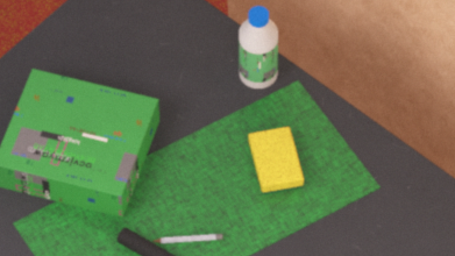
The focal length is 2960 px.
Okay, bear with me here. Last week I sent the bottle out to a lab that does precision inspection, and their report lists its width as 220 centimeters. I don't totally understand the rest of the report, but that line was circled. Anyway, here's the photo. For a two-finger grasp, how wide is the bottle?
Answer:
I think there's been a mix-up: it looks like 5 centimeters, not 220 centimeters.
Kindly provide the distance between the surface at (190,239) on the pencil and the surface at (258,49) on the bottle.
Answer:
30 centimeters
